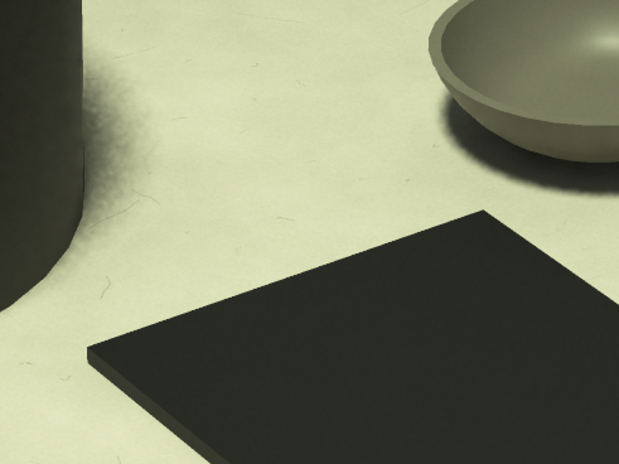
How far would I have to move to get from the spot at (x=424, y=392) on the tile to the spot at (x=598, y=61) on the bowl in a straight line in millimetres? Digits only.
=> 156
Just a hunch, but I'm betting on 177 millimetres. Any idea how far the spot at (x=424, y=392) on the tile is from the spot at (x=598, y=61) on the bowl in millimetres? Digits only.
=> 156
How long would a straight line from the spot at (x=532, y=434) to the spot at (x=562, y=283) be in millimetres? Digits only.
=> 64
